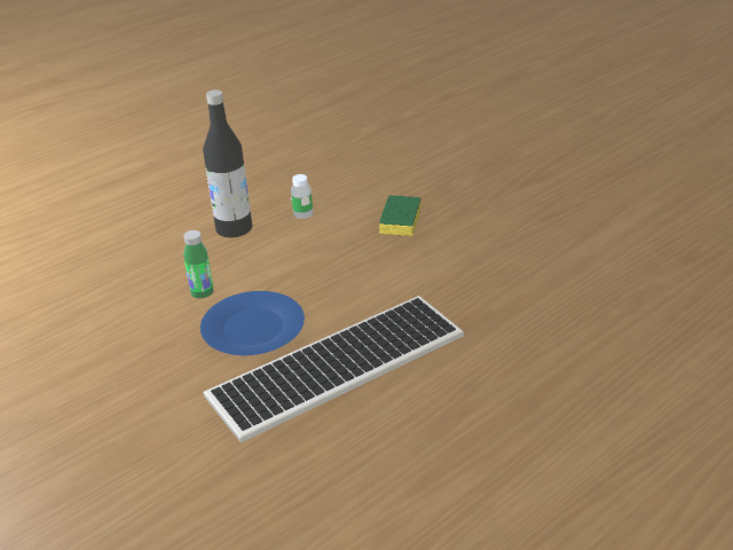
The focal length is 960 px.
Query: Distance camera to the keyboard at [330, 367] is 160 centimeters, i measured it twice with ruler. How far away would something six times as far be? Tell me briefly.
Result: That comes to 960 centimeters.
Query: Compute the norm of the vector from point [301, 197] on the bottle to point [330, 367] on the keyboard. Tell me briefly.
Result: I get 50 centimeters.
